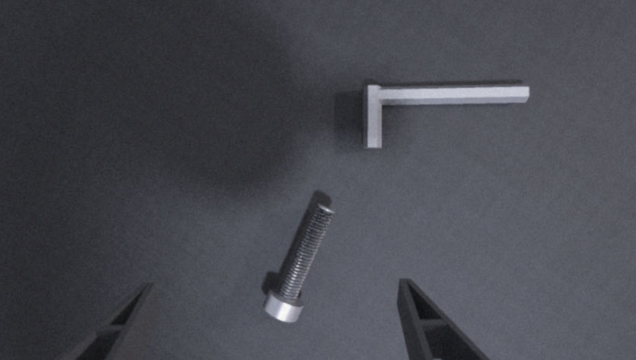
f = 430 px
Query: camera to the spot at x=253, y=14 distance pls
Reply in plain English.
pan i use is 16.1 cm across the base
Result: 22.7 cm, roughly.
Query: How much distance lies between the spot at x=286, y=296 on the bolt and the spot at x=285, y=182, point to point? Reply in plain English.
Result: Roughly 5.8 cm.
